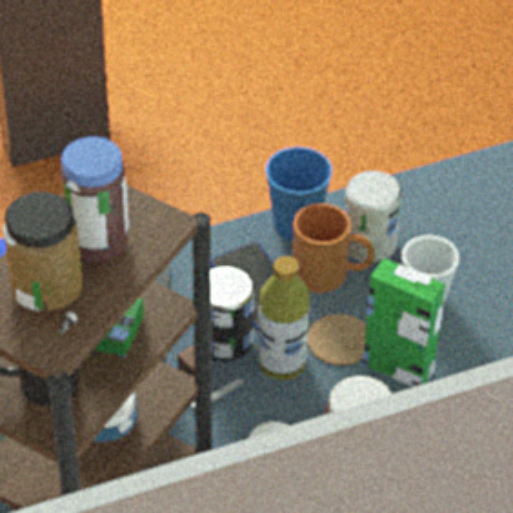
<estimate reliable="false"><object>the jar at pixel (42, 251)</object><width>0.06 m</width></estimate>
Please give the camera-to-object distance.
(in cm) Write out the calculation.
True size ≈ 7.3 cm
Endpoints: (5, 254), (78, 247)
Size in the image = √((78 - 5)² + (254 - 247)²) = 73 px
Focal length ≈ 1860 px
Distance from the camera = focal length · true size / size in the image = 1860 · 7.3 / 73 = 186.0 cm
